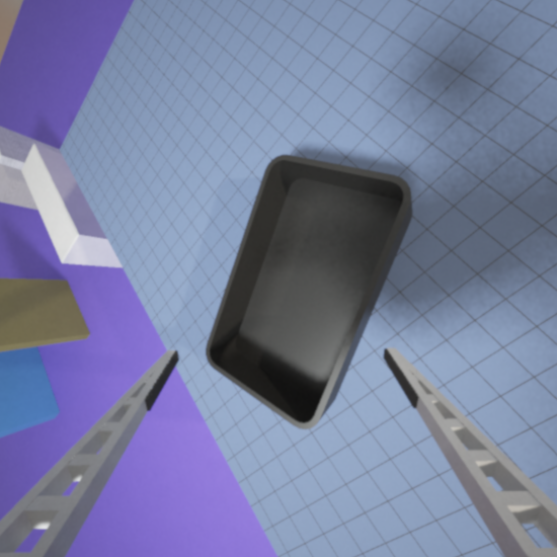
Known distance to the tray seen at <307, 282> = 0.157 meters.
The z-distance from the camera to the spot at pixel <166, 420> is 1.221 meters.
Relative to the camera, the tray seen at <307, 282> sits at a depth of 0.157 meters.
